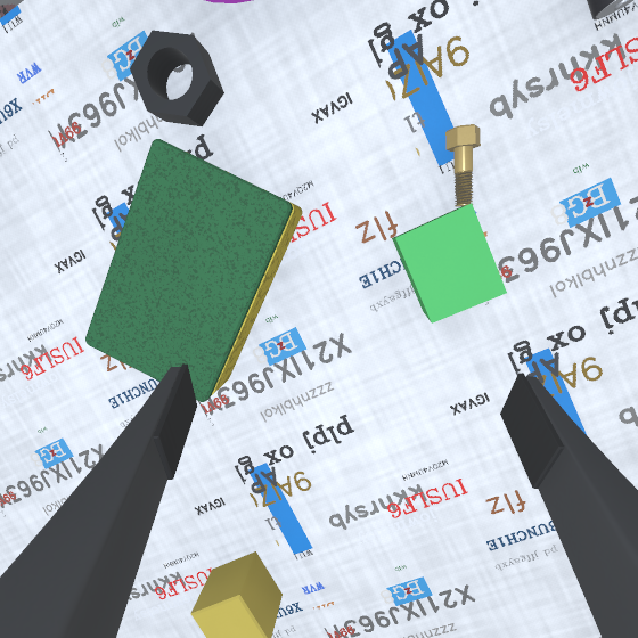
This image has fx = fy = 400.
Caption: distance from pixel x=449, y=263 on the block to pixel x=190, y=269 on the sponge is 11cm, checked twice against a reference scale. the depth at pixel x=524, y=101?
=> 17.6cm
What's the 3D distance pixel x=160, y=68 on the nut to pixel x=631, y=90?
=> 20.6cm
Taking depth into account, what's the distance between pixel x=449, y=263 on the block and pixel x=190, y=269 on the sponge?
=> 11cm
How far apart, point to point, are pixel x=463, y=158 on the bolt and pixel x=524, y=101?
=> 3.8cm
